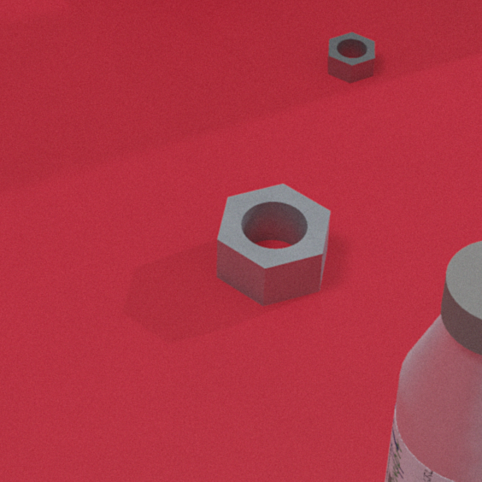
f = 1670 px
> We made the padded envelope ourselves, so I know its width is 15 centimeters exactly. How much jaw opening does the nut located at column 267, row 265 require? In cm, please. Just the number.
4
